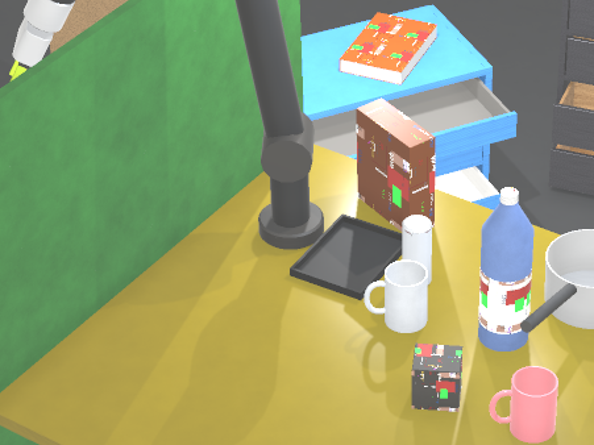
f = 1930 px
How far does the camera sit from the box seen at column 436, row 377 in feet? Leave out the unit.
10.5
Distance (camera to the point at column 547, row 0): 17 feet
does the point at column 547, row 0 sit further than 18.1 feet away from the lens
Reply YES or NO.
NO
